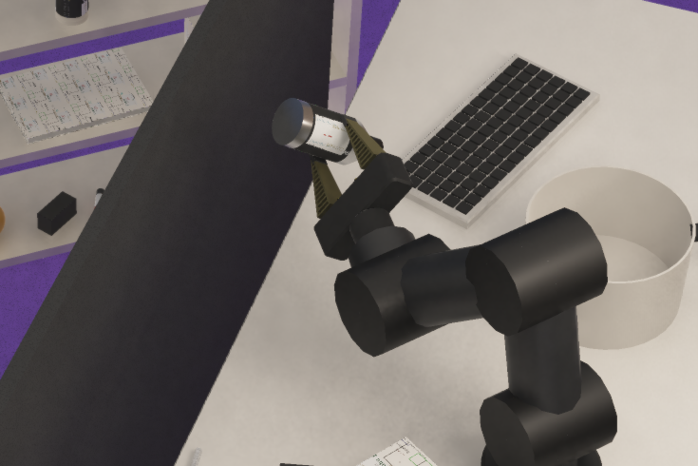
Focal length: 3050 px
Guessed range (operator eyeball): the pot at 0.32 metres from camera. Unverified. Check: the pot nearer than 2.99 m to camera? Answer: No
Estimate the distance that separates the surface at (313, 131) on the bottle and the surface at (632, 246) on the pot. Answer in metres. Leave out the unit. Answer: 0.46
